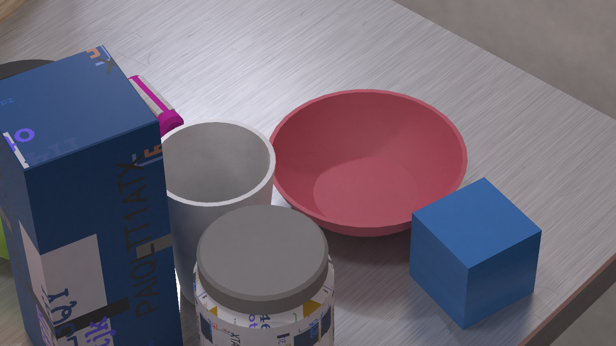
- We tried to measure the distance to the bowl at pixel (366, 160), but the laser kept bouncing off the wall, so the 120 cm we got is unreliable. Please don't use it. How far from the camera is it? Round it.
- Relative to the camera, the bowl at pixel (366, 160) sits at a depth of 101 cm.
